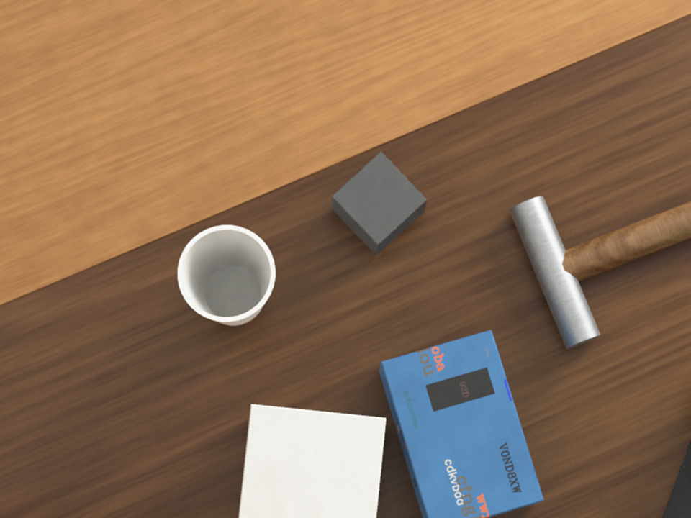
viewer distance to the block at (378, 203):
1.44 m
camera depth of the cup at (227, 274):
1.48 m
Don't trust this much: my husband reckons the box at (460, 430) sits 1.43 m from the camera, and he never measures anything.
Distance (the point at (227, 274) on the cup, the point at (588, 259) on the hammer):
0.26 m
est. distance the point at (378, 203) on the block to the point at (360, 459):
0.19 m
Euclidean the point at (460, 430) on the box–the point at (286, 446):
0.12 m
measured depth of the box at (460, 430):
1.4 m
